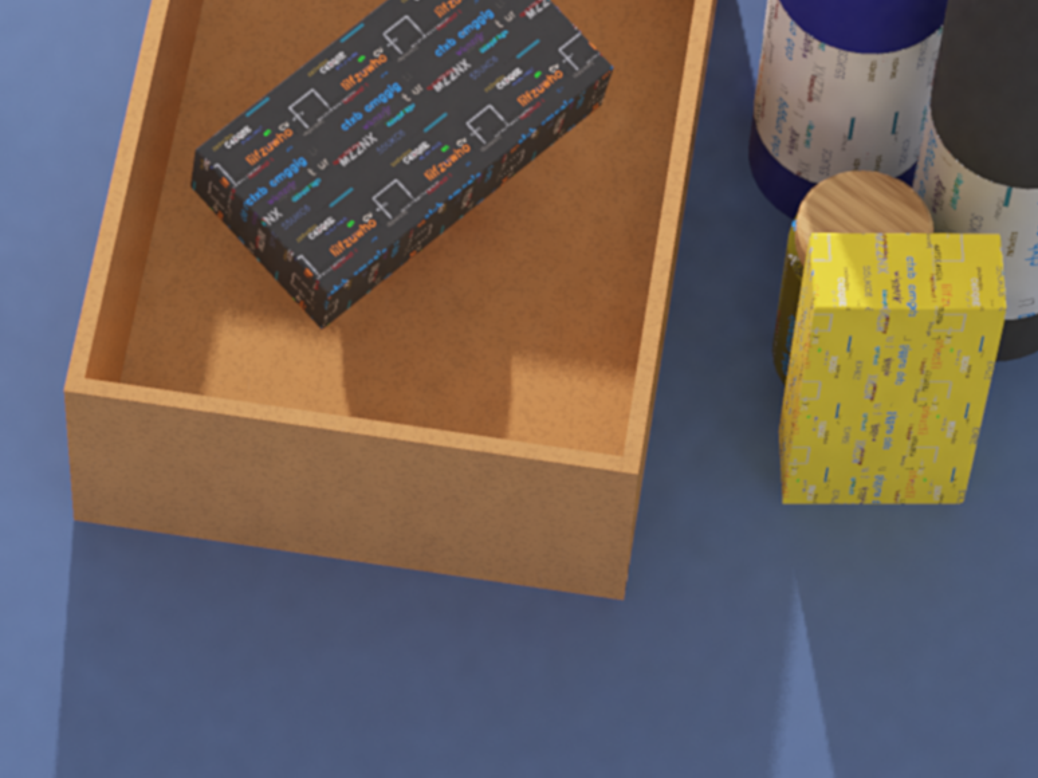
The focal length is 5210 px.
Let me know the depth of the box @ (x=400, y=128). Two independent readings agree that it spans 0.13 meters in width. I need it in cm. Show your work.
Physical size ≈ 13.0 cm (as stated)
Edges: (333, 41), (468, 210)
Size in pixels = √((468 - 333)² + (210 - 41)²) = 216 px
Distance = focal length · physical size / size in pixels = 5210 · 13.0 / 216 = 313.6 cm
